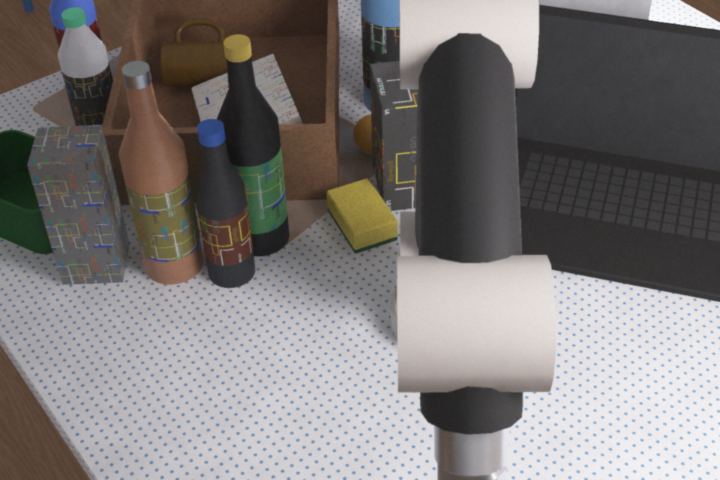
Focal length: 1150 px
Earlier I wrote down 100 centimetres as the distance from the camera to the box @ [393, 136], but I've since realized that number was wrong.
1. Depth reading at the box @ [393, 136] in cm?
I'd say 143.3 centimetres.
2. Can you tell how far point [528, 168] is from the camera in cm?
Close to 155.7 centimetres.
